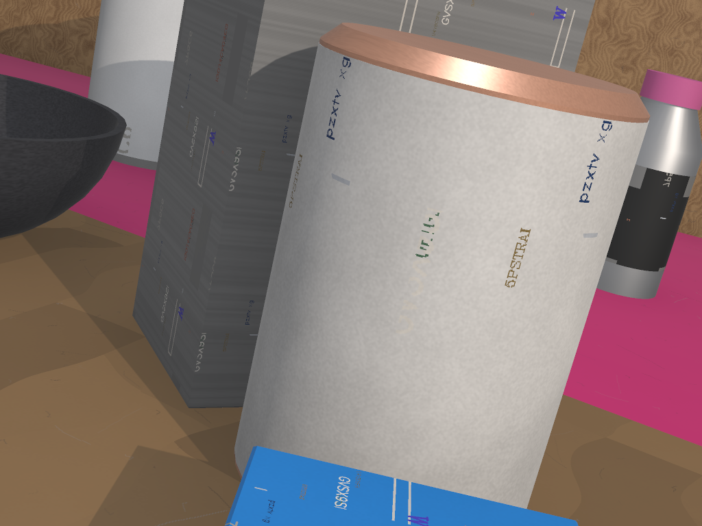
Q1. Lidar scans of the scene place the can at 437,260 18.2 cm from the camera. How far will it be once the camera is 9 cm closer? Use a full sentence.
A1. That comes to 9.2 cm.

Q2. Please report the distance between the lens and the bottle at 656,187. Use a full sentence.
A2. The camera is separated from the bottle at 656,187 by 45.4 cm.

